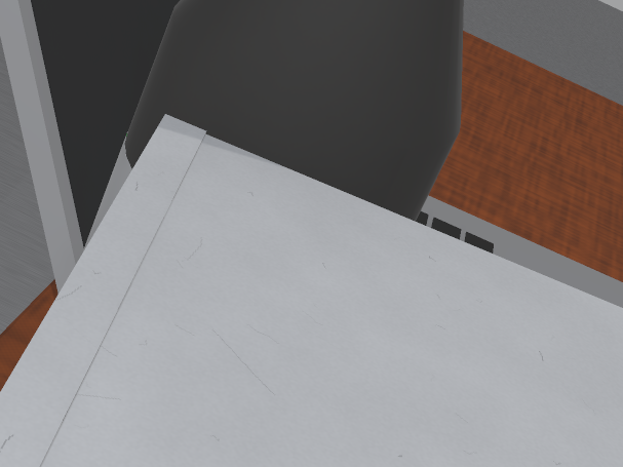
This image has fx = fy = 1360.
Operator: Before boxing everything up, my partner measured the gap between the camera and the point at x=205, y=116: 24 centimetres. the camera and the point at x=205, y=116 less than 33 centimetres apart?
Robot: yes
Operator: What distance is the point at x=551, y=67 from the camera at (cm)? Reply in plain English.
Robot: It's 297 centimetres away.
